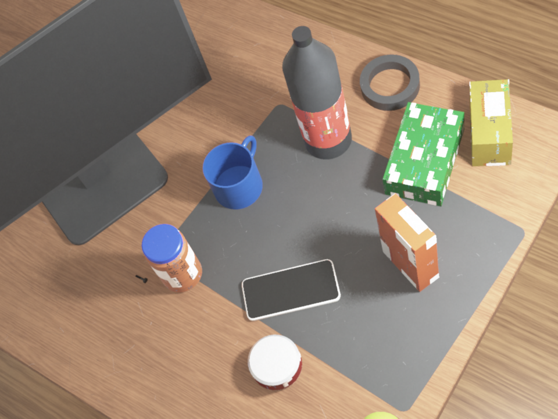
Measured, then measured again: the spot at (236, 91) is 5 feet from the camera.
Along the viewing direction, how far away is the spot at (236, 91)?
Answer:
5 feet.
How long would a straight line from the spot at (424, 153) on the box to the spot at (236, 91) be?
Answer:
1 foot.
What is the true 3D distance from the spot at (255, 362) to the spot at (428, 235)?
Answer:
1 foot.
